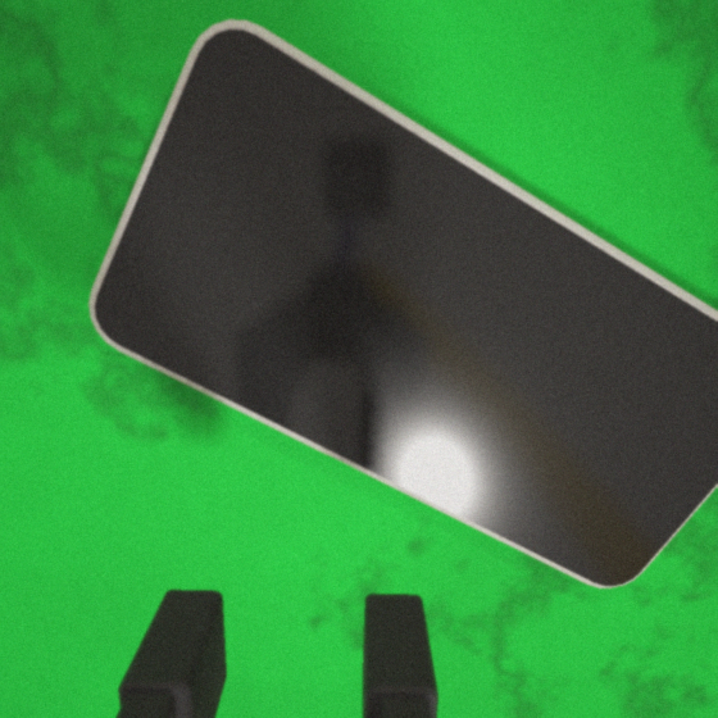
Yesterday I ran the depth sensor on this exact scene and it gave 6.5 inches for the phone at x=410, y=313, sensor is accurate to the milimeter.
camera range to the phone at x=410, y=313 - 6.5 inches
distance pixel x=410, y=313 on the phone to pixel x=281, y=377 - 1.8 inches
